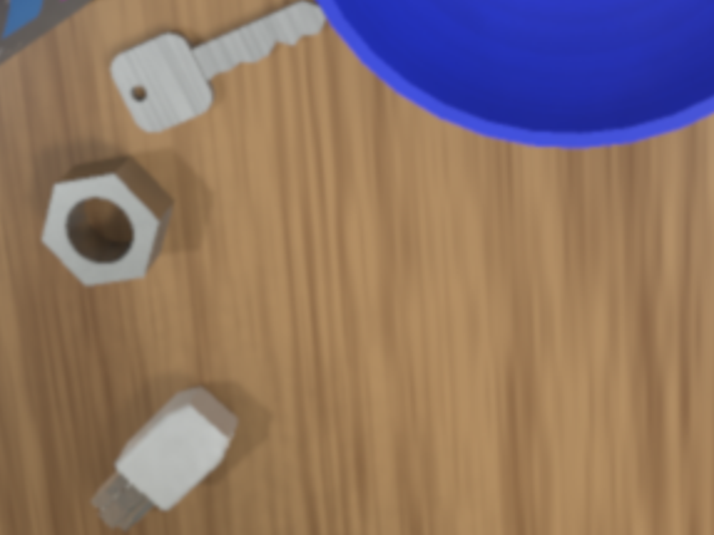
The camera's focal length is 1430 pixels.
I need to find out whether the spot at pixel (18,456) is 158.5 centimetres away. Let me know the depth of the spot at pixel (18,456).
Relative to the camera, the spot at pixel (18,456) sits at a depth of 37.2 centimetres.
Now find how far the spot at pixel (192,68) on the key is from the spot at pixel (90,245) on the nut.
The straight-line distance between the spot at pixel (90,245) on the nut and the spot at pixel (192,68) on the key is 5.1 centimetres.
